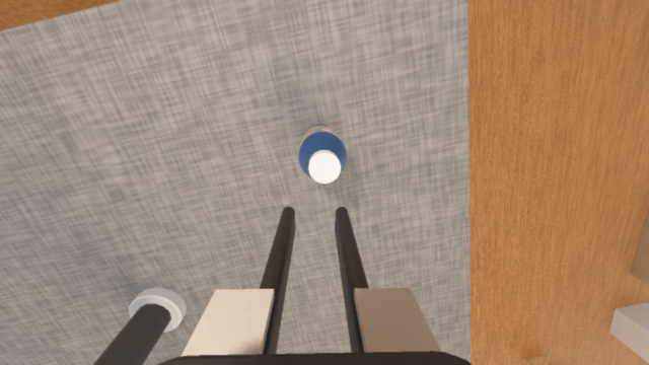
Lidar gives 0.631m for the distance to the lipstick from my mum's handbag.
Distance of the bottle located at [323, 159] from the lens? 0.22m from the camera.
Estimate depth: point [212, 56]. I'd estimate 0.308m.
